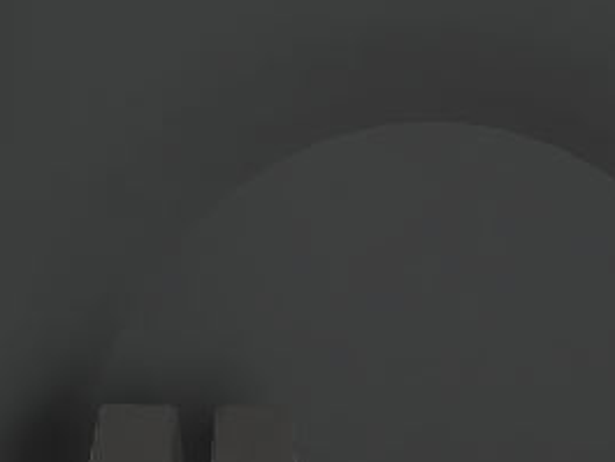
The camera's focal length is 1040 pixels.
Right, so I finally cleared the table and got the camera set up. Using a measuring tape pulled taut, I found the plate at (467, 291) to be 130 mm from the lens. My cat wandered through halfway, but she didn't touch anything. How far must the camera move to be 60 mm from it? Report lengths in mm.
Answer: 70
